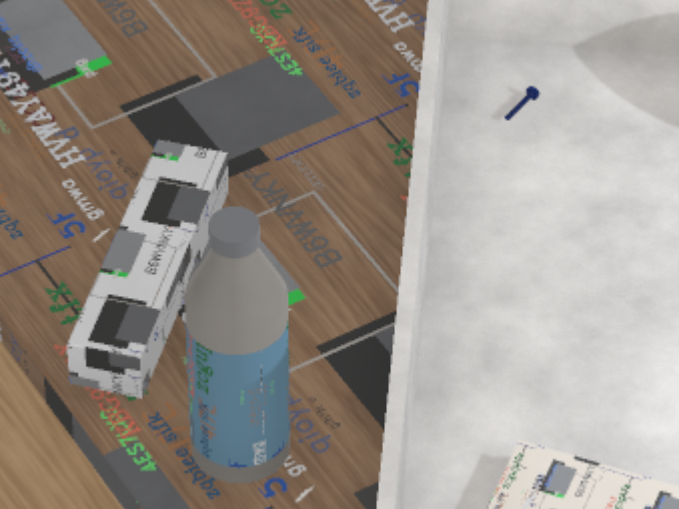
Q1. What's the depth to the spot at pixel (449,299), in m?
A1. That's 2.33 metres.

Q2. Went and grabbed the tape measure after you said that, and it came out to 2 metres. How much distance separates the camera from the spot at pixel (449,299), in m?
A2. From what you told me, 2 metres.

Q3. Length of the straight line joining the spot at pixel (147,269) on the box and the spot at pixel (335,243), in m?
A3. Straight line: 0.12 metres.

